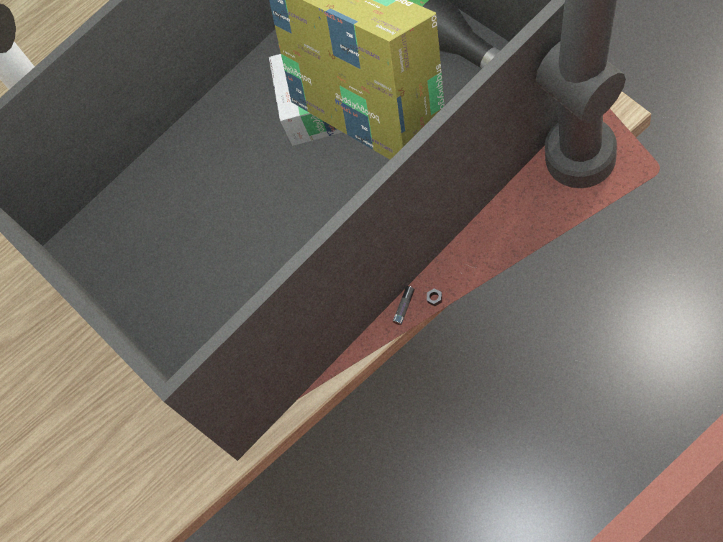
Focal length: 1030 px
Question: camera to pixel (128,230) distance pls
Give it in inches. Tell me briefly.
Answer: 49.6 inches or so.

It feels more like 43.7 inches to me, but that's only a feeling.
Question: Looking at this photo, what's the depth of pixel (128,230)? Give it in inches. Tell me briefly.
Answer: Estimated at 49.6 inches.

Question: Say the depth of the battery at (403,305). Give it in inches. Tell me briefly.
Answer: 44.9 inches.

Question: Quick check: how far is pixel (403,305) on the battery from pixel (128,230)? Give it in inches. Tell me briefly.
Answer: They're about 14.4 inches apart.

